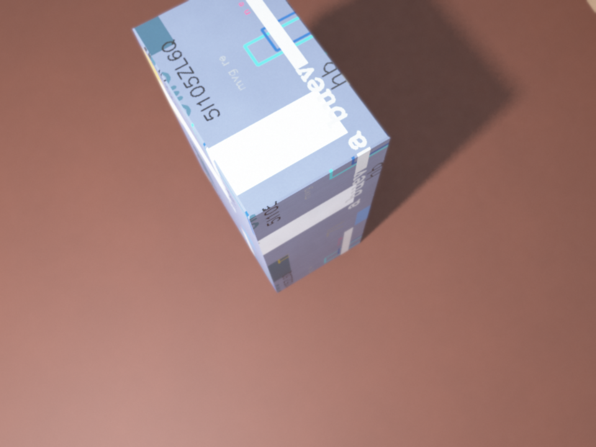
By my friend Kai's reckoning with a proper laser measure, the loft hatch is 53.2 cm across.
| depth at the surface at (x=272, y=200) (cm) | 19.9 |
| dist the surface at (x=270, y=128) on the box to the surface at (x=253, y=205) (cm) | 3.4 |
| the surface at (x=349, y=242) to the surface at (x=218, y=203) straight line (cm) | 9.9 |
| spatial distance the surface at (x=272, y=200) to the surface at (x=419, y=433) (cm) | 19.6 |
